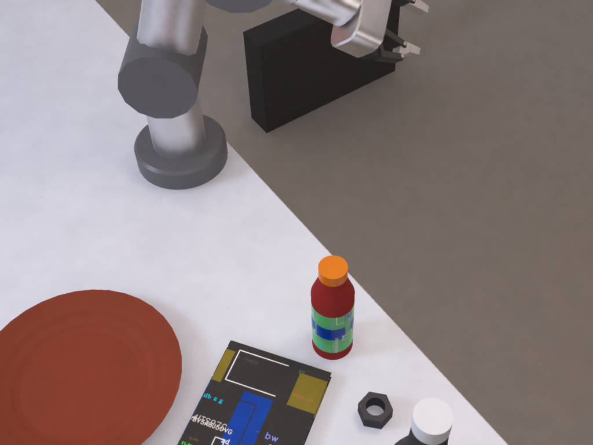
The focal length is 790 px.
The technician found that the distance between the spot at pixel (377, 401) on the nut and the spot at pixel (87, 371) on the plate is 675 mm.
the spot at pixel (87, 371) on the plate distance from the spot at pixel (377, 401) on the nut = 675 mm
